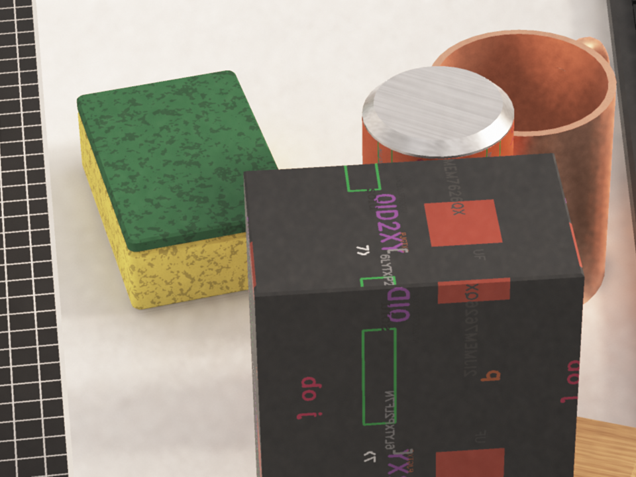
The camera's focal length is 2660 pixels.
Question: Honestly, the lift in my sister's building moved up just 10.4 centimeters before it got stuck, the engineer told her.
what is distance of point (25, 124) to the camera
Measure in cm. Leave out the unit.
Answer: 233.8

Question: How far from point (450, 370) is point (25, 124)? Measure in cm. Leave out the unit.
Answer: 155.3

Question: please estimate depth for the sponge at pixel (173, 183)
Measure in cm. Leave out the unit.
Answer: 105.7

